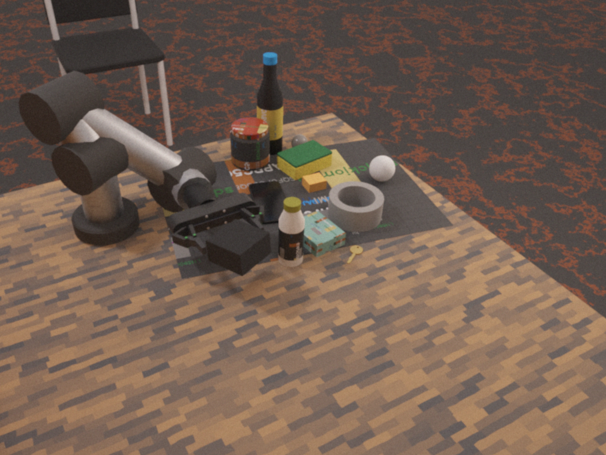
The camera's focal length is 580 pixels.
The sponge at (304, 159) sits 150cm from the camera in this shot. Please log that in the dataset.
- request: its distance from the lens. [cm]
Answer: 150cm
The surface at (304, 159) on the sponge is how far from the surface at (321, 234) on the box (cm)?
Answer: 30cm
